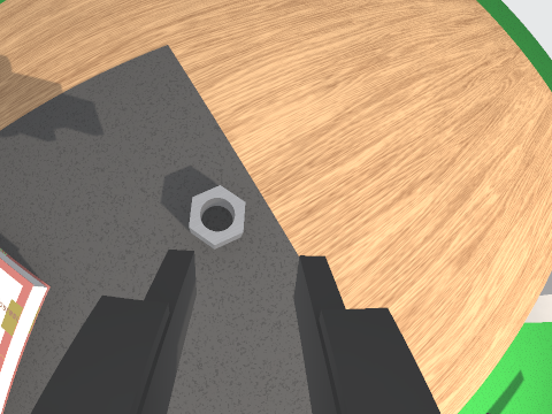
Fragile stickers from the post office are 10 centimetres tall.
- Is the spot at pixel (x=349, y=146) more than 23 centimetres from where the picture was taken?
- yes
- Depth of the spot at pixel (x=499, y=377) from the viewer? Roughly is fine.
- ~115 centimetres
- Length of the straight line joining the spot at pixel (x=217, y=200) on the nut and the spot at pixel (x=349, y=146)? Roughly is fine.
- ~13 centimetres
